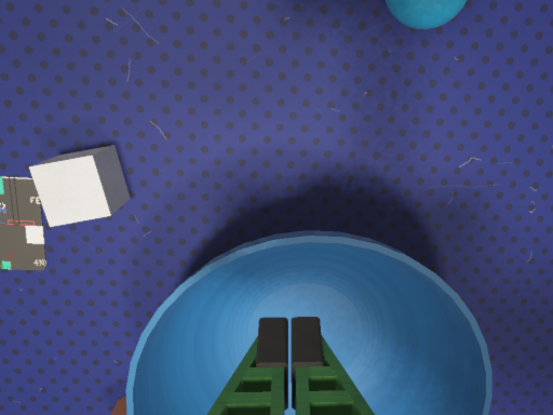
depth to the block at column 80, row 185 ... 22.4 centimeters.
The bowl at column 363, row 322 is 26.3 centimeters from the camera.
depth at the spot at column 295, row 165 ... 24.1 centimeters.
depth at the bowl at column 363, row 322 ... 26.3 centimeters.
